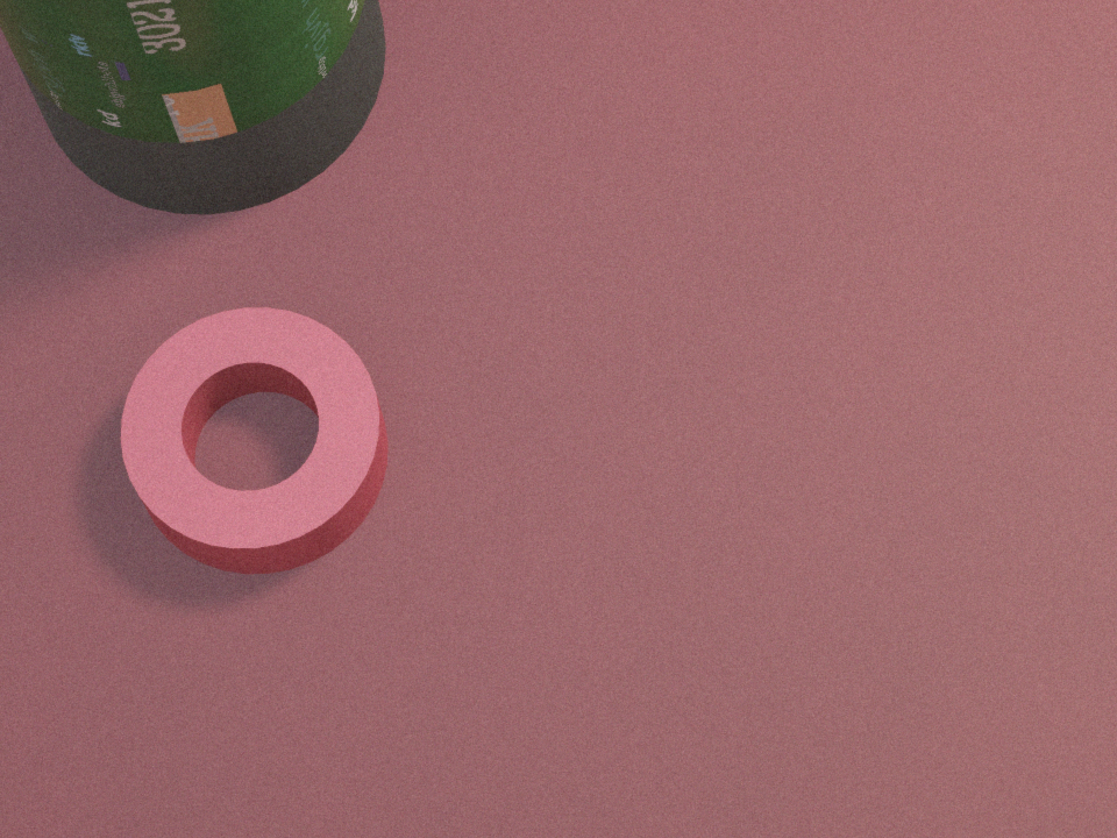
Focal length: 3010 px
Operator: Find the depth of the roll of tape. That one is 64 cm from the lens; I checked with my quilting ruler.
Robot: 64 cm
